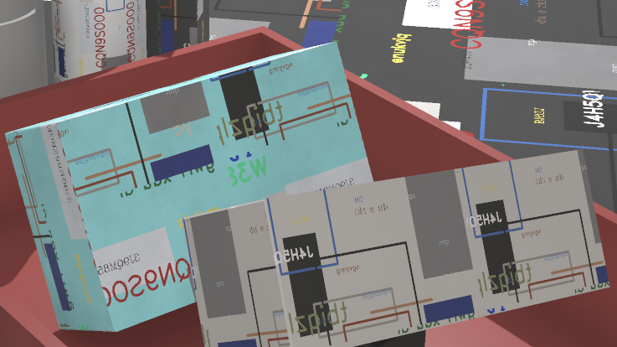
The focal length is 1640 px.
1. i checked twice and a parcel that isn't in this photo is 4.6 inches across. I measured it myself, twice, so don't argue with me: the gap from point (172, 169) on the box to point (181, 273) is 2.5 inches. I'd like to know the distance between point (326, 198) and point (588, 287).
7.5 inches
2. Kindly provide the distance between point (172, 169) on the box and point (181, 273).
2.5 inches
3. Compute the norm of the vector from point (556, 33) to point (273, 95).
20.3 inches
